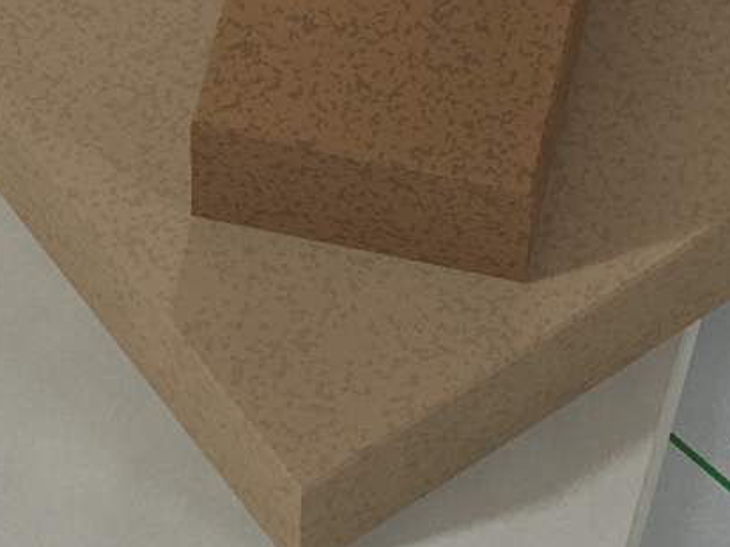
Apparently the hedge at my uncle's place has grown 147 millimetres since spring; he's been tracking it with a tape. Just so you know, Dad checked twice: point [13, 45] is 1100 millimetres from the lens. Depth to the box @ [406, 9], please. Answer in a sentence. The camera is 1063 millimetres from the box @ [406, 9].
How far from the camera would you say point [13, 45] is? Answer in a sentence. The stated value is 1100 millimetres.
